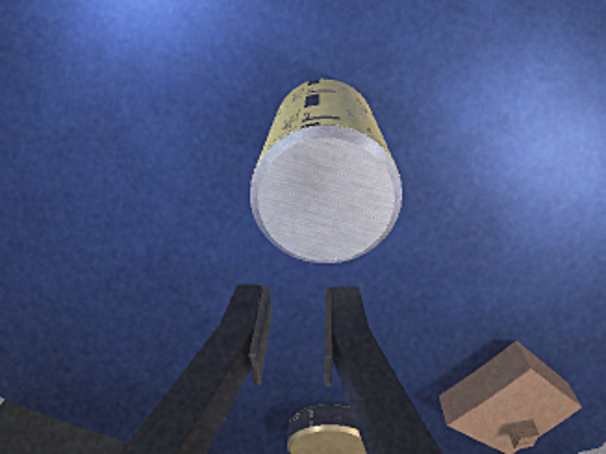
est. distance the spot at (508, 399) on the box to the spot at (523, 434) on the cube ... 5.4 centimeters
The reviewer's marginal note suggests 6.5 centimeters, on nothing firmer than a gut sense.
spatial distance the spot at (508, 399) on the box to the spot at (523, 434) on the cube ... 5.4 centimeters
